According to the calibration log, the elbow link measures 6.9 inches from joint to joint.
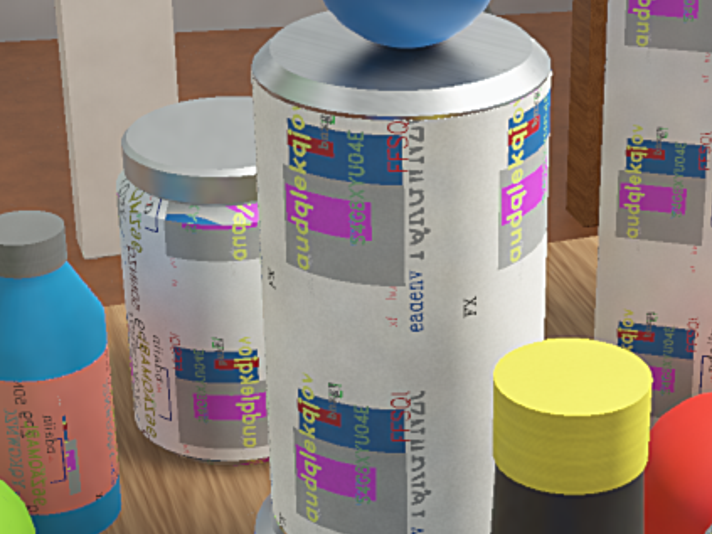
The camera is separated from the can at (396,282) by 16.3 inches.
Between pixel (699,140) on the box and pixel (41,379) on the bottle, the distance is 9.8 inches.
